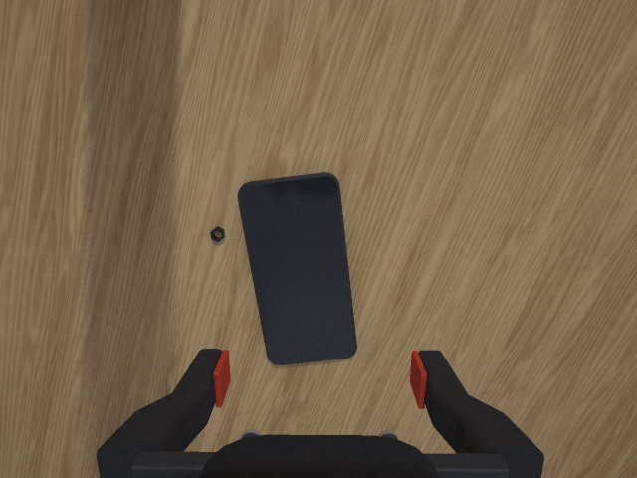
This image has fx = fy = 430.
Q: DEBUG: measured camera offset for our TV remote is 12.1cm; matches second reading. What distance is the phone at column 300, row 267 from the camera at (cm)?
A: around 32.5cm
